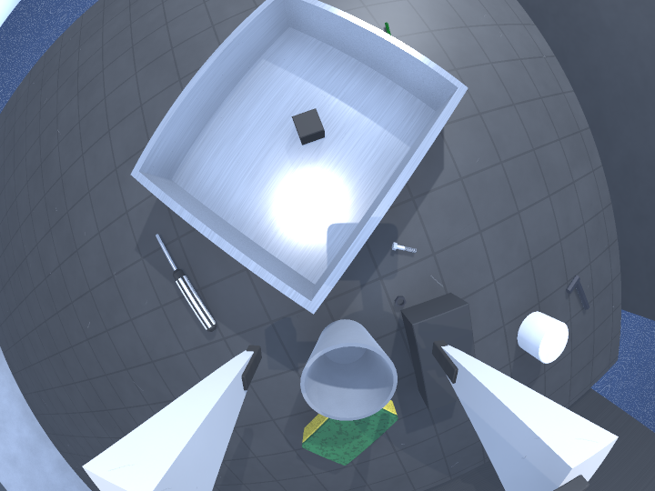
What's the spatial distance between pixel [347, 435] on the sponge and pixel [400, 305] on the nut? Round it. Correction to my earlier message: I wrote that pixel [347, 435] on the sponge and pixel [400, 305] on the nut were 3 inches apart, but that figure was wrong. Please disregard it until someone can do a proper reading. 6 inches.
